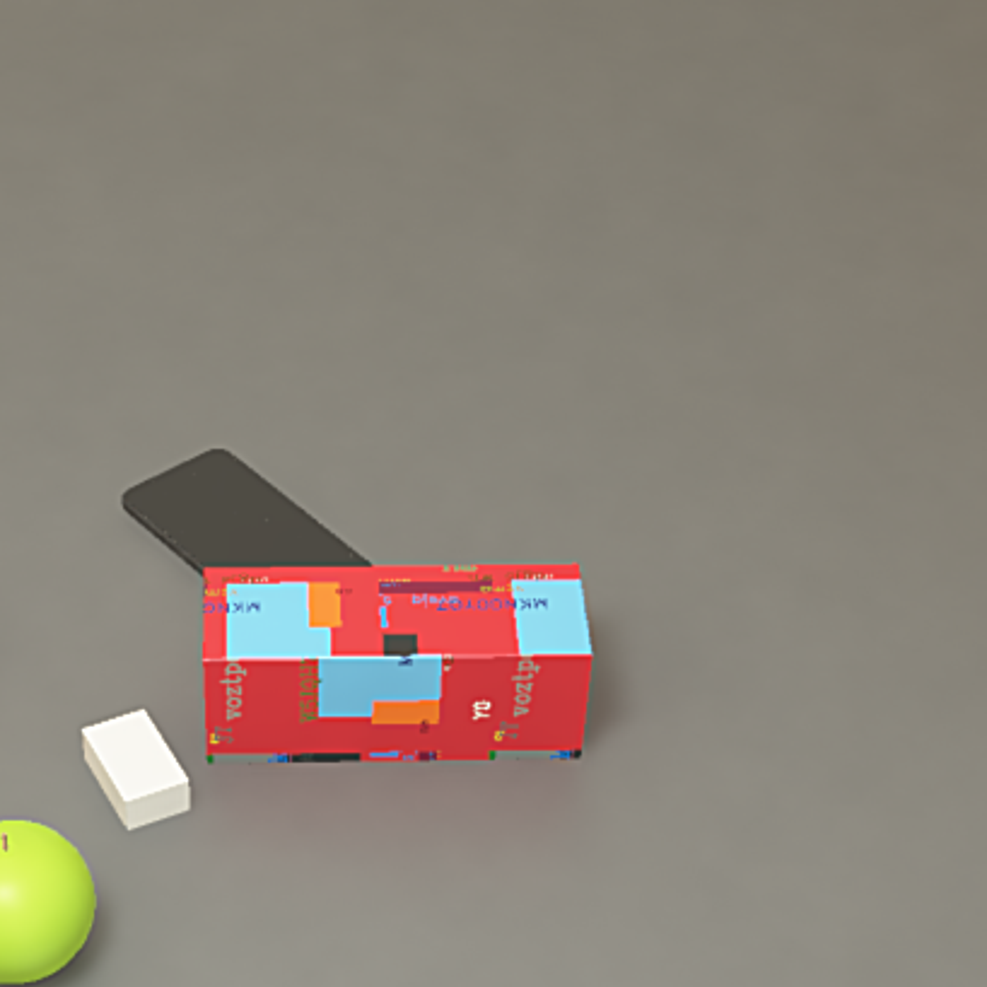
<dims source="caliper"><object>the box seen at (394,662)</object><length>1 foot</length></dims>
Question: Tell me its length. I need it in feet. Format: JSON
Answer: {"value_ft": 1}

